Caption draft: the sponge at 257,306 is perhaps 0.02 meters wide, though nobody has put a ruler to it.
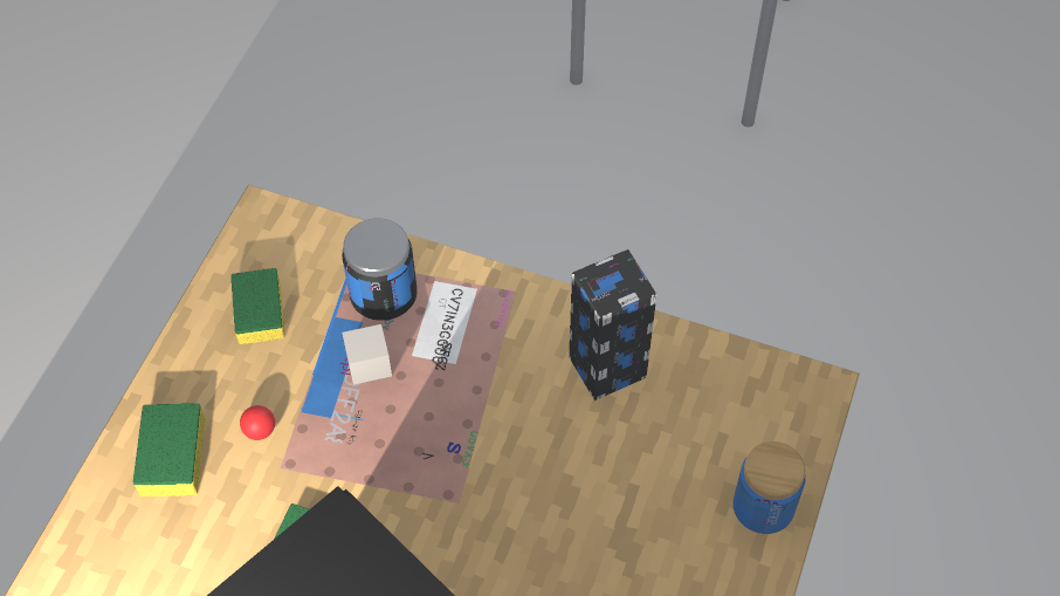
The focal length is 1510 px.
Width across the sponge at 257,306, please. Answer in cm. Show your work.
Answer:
Depth ~ 192.4 cm
Edges: (233, 308), (281, 303)
Size in pixels = sqrt((281 - 233)**2 + (308 - 303)**2) = 48 px
Real size = depth * size in pixels / focal length = 192.4 * 48 / 1510 = 6.1 cm
